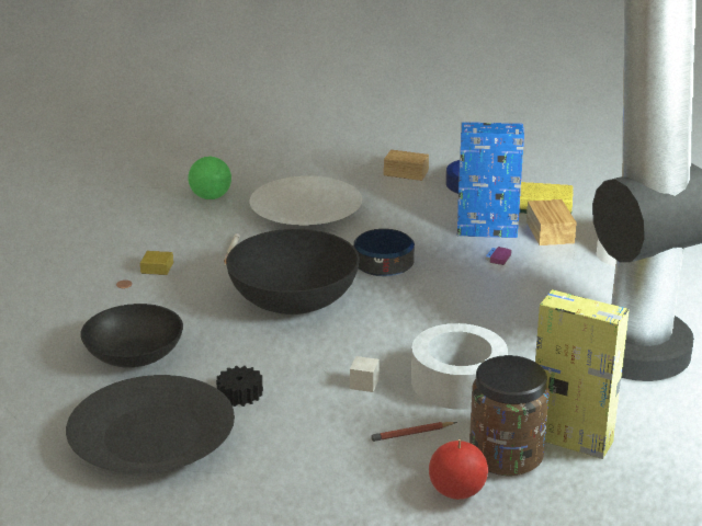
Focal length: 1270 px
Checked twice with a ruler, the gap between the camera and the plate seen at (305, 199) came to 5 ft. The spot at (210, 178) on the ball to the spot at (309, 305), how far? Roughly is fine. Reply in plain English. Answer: 1 ft
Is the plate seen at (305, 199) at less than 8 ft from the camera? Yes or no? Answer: Yes
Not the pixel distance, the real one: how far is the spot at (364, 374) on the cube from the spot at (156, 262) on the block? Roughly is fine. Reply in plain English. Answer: 1 ft
